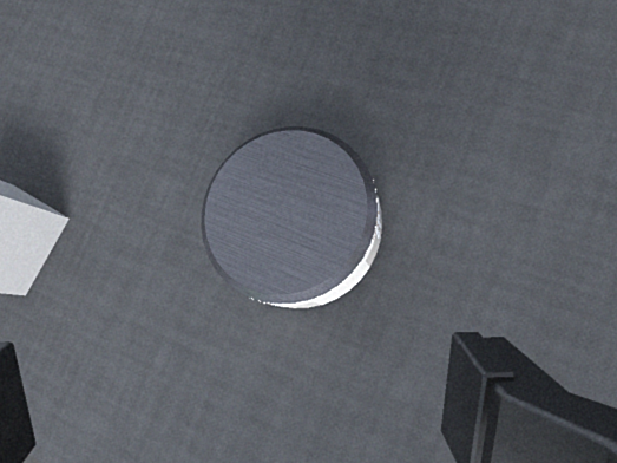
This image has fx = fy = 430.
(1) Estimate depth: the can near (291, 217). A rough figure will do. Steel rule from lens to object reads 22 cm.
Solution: Depth: 22 cm.
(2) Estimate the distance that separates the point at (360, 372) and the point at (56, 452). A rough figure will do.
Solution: It comes to 20 cm.
